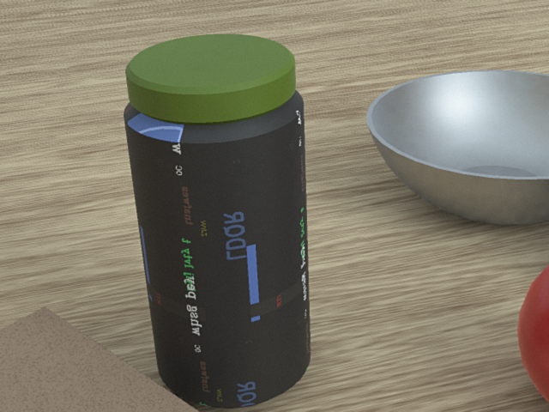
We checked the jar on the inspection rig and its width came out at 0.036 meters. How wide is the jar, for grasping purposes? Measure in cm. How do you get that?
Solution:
True span ≈ 3.6 cm (as stated)
No estimate is needed, so the answer is 3.6 cm.
